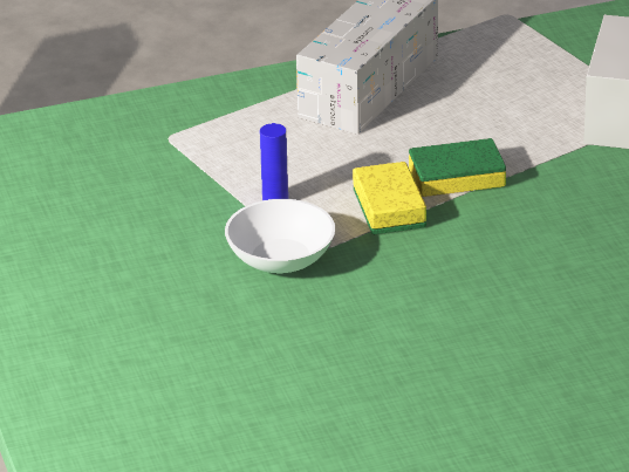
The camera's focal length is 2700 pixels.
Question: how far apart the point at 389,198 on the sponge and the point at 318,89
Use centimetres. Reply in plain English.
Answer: My estimate is 20 centimetres.

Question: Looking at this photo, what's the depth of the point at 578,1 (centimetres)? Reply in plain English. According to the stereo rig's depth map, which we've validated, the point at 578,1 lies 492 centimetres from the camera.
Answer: Depth: 492 centimetres.

